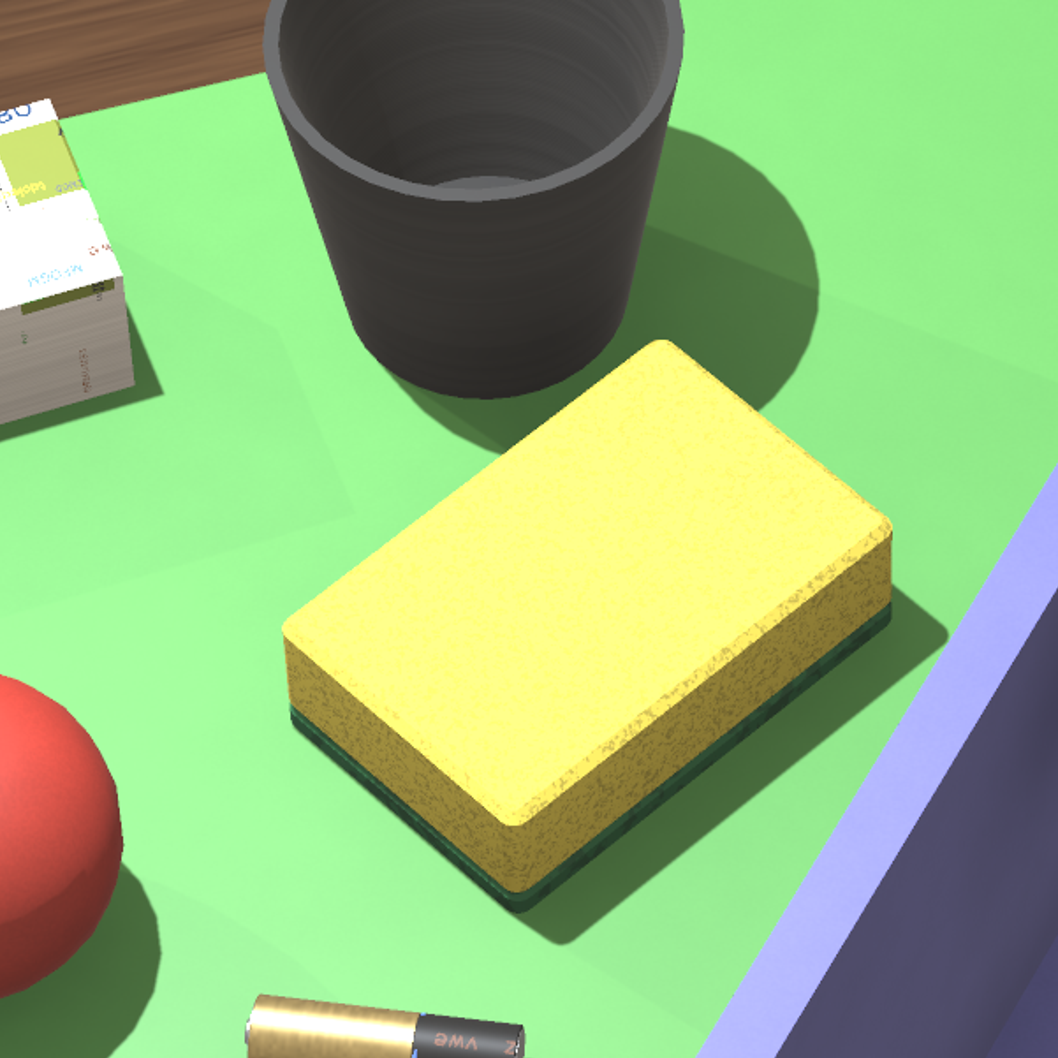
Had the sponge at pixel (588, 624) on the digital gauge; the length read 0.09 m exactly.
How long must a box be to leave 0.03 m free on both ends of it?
0.15 m
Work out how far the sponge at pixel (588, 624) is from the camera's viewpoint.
1.34 m
